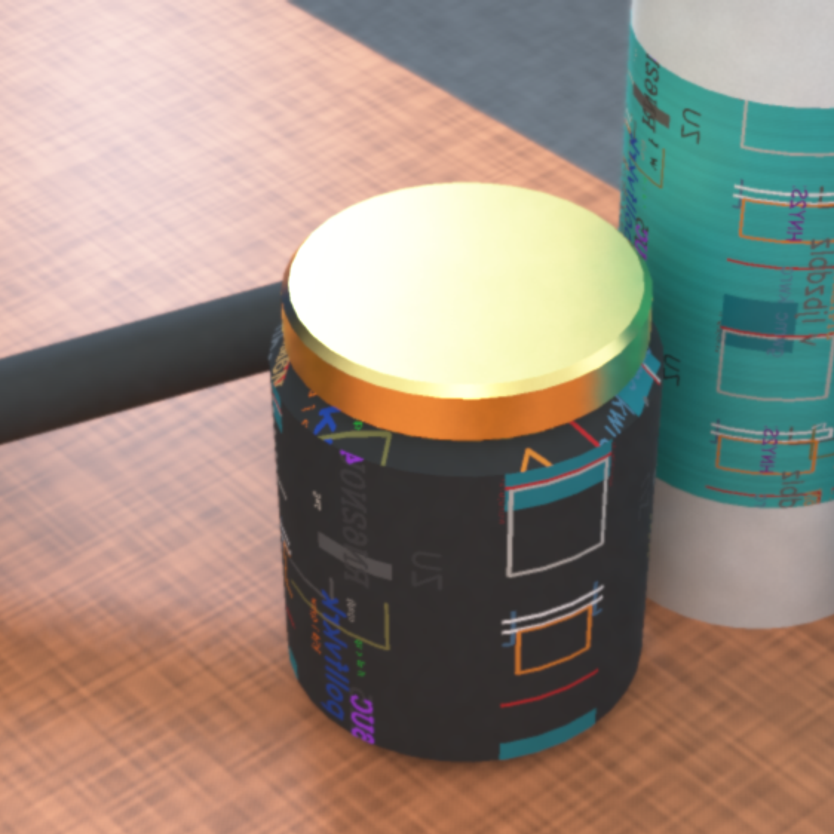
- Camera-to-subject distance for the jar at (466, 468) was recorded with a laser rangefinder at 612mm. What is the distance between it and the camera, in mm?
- The camera is 612mm from the jar at (466, 468).
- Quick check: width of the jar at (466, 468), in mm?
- 109mm
